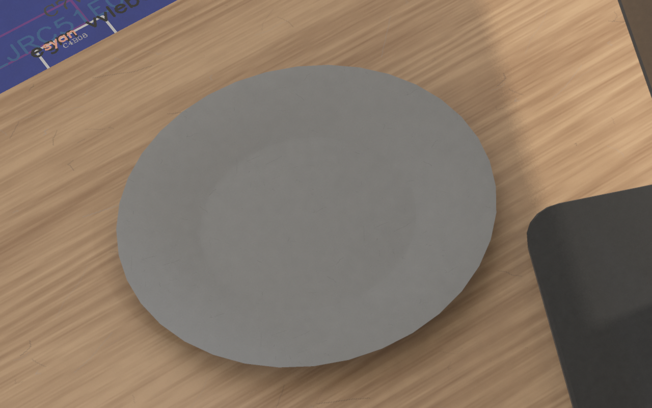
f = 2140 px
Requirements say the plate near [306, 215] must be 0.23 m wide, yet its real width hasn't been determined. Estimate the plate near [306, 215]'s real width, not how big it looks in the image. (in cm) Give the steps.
Distance: about 133.5 cm
Edge pixels: (118, 250), (494, 181)
Size in pixels = sqrt((494 - 118)^2 + (250 - 181)^2) = 382 px
Real size = distance * size in pixels / focal length = 133.5 * 382 / 2140 = 23.8 cm
